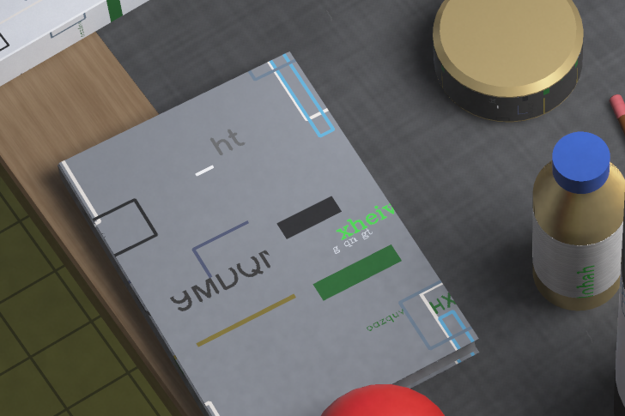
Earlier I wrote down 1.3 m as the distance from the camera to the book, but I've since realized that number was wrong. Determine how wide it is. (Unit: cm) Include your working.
Distance from the camera: about 172.3 cm
Endpoints: (152, 328), (380, 190)
Size in pixels = sqrt((380 - 152)^2 + (328 - 190)^2) = 267 px
Focal length: about 3160 px
True size = distance from the camera * size in pixels / focal length = 172.3 * 267 / 3160 = 14.6 cm
